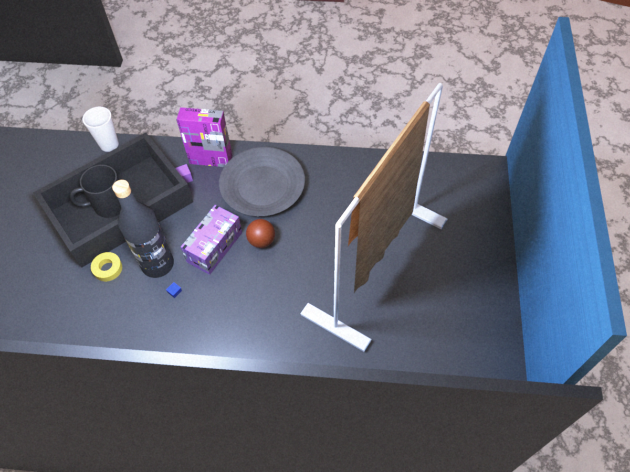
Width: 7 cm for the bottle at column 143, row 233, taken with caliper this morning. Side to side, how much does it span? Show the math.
Actual size = 7.0 cm (your figure)
Answer: 7.0 cm
